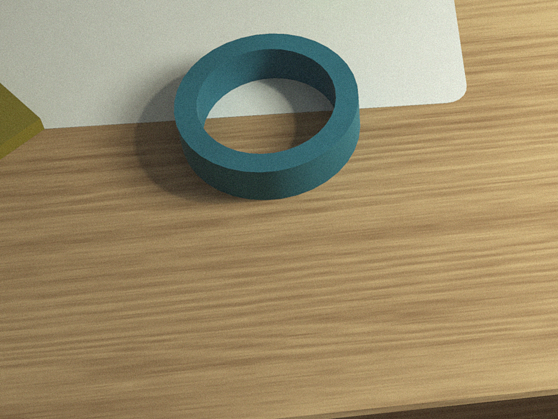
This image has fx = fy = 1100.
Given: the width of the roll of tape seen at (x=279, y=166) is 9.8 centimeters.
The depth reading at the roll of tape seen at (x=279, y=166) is 56.5 centimeters.
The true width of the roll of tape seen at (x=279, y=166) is 9.8 centimeters.
